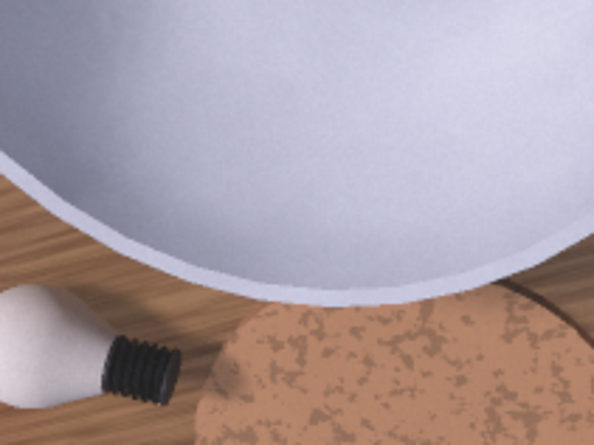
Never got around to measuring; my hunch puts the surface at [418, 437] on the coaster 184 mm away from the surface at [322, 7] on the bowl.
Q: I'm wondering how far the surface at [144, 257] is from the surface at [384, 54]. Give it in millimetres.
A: 52 mm
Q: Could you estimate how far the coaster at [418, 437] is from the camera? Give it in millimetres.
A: 197 mm
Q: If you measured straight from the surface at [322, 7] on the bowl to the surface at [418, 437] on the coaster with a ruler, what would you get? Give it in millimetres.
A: 91 mm
